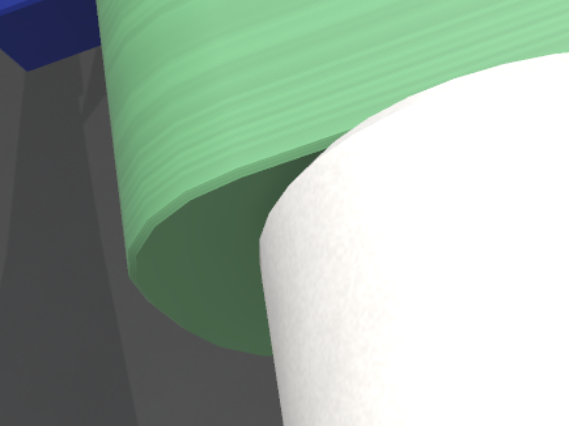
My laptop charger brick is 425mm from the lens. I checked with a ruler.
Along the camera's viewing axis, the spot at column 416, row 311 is 248mm out.
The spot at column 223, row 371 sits 520mm from the camera.
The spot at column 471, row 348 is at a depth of 243mm.
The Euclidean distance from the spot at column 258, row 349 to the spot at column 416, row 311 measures 65mm.
